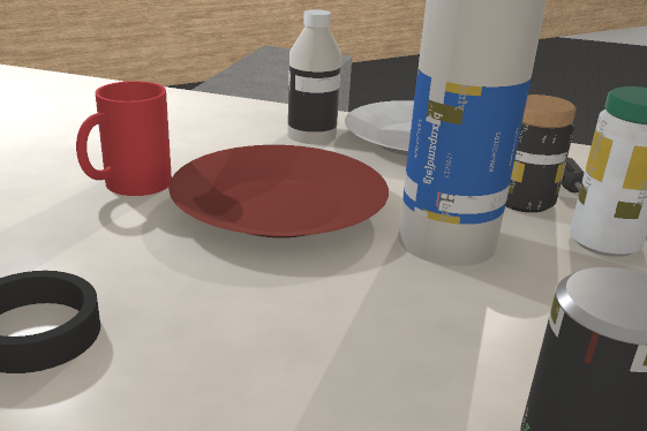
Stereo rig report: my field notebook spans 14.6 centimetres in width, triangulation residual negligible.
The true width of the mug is 9 centimetres.
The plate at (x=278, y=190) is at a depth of 73.3 centimetres.
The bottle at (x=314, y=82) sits 81.9 centimetres from the camera.
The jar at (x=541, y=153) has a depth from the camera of 67.5 centimetres.
